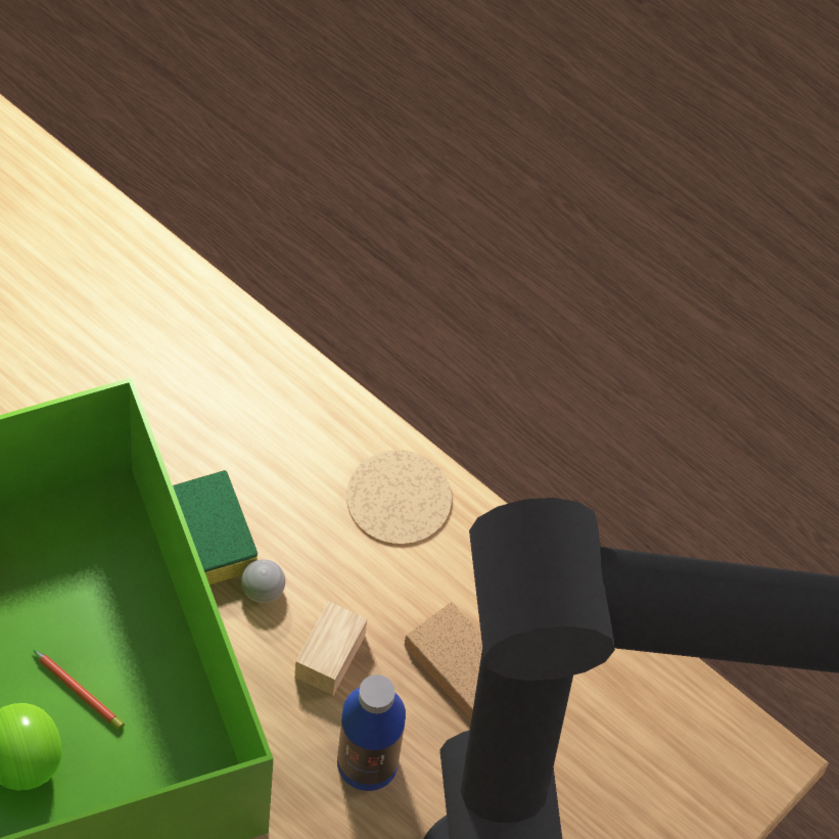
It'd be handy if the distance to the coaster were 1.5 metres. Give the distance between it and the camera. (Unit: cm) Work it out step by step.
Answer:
Actual size ~ 9.6 cm
Opposite edges: (346, 497), (451, 497)
Size in pixels = 451 - 346 = 105 px
Focal length ~ 3150 px
Depth = focal length * actual size / size in pixels = 3150 * 9.6 / 105 = 288.0 cm
